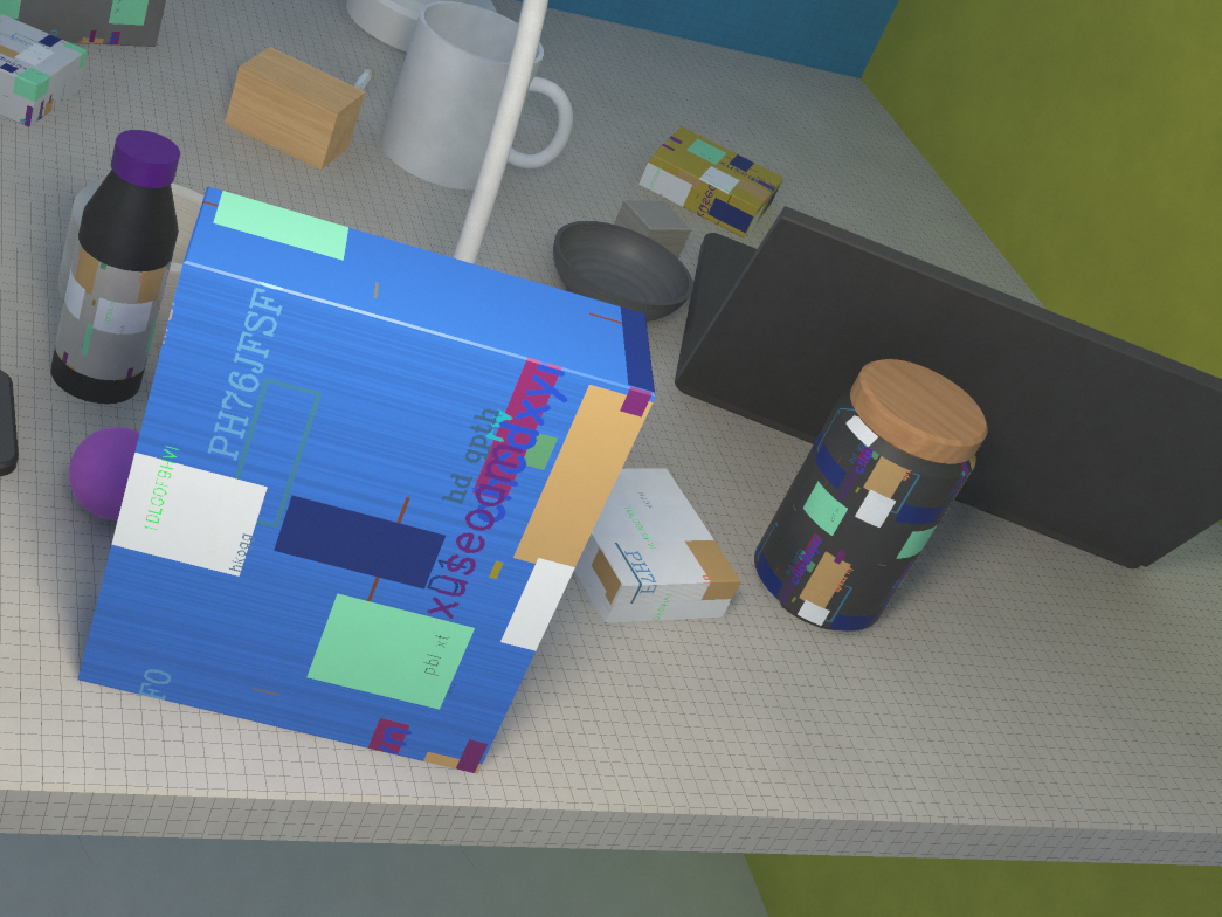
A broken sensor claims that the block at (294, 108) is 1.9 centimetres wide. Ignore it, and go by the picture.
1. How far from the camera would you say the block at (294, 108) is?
Maybe 108.6 centimetres.
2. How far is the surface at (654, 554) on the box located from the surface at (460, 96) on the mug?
Around 39.9 centimetres.
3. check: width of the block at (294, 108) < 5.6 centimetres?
Nope
